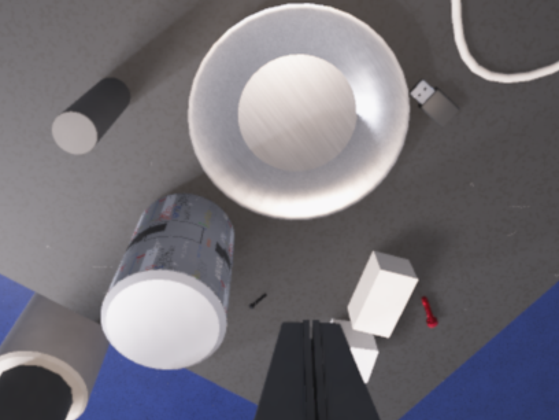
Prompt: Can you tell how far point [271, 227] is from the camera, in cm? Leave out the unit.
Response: 40.4

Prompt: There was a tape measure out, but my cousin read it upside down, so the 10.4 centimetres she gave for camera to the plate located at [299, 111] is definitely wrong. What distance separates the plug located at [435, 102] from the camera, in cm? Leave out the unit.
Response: 35.5

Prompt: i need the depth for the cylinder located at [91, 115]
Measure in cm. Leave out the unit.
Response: 28.2

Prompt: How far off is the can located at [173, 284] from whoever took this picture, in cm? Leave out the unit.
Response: 29.3

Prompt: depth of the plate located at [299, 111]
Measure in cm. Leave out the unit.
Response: 35.9

